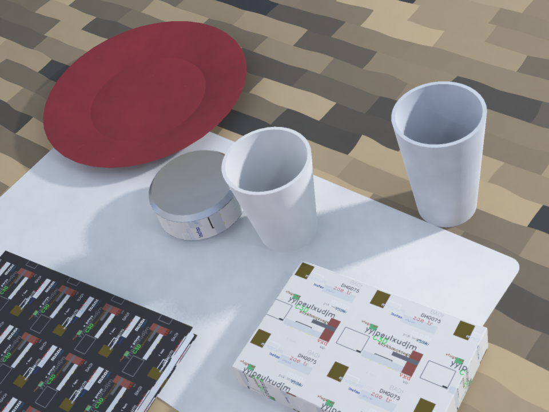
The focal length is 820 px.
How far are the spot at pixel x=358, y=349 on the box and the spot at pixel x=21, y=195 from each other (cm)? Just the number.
40.4
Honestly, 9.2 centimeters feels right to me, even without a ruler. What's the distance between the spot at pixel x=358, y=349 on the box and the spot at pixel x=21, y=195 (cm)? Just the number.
40.4
